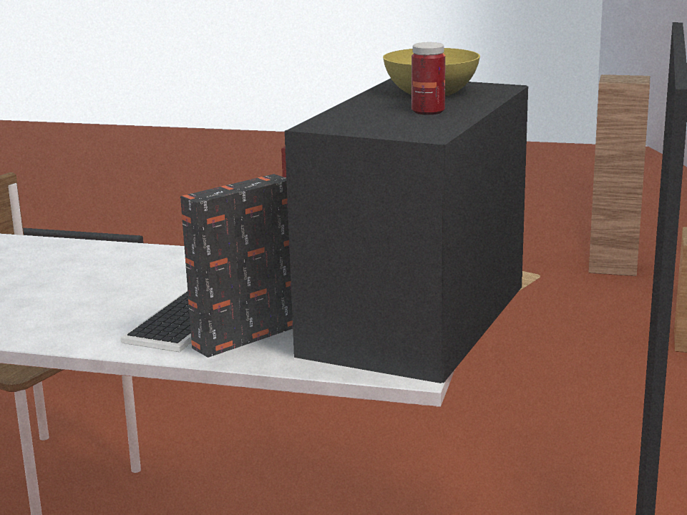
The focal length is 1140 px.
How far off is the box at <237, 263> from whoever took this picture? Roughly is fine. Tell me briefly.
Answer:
Looks like 2.1 m.
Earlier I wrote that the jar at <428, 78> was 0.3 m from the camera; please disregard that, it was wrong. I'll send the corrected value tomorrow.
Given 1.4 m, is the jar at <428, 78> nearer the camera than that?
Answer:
No
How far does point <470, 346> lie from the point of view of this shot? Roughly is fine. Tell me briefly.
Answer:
Depth: 2.1 m.
